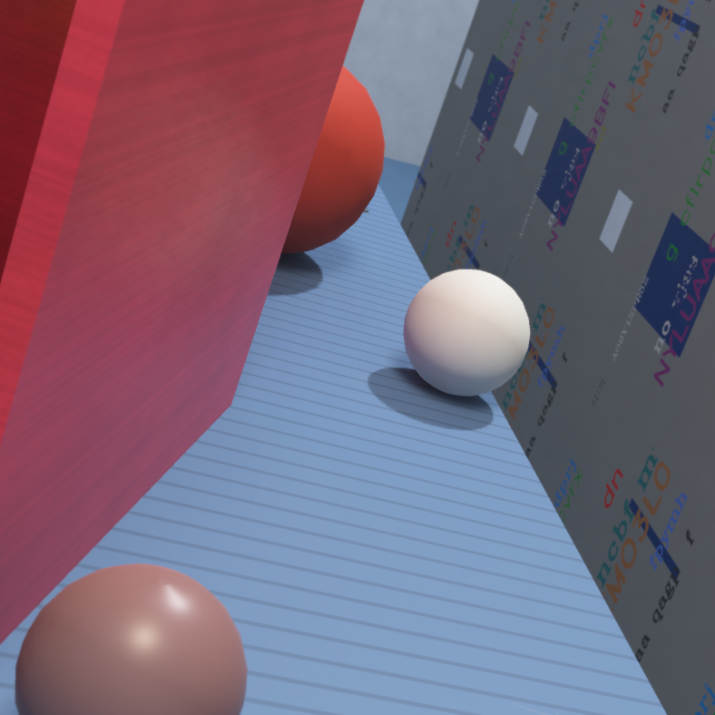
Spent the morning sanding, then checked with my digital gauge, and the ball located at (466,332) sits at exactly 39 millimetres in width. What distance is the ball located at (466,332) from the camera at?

450 millimetres

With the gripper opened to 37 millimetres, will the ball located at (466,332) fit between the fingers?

no

